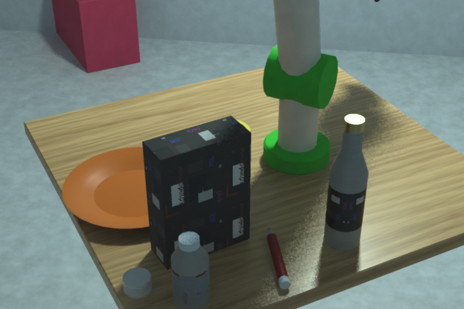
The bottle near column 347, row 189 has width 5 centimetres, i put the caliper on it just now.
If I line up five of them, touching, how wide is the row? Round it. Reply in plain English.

Going by the figure you gave, it's 25 centimetres.

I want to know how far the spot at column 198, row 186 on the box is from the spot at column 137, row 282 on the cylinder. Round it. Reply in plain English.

Straight line: 15 centimetres.

